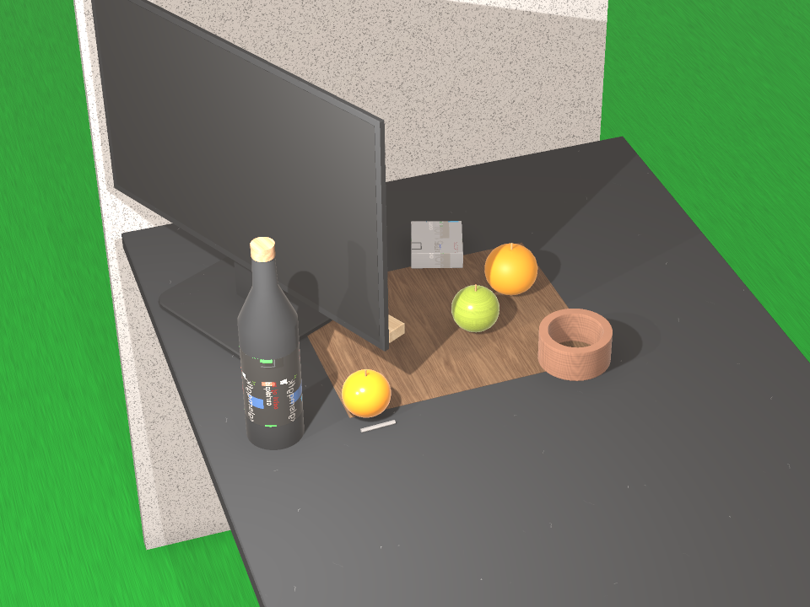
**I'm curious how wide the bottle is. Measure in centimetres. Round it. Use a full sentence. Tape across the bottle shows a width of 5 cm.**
Width-wise, the bottle comes in at 5 cm.

